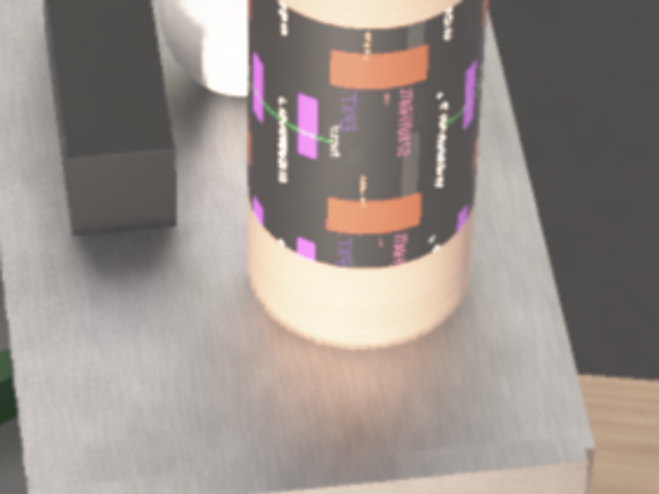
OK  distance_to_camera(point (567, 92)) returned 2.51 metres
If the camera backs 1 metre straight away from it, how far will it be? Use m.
3.51 metres
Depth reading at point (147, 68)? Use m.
approx. 1.16 metres
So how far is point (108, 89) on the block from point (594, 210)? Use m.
approx. 1.31 metres
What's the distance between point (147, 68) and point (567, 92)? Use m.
approx. 1.36 metres
